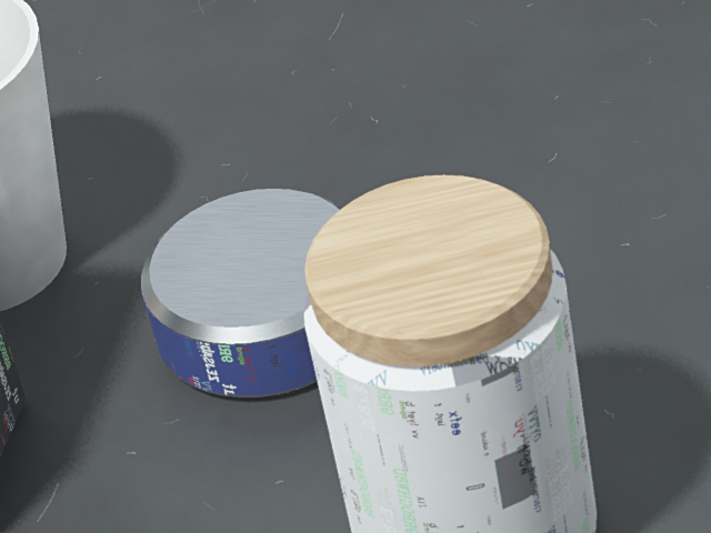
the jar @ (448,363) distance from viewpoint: 0.769 m
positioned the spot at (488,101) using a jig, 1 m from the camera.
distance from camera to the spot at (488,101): 1 m
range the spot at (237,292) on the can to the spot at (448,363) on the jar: 0.169 m
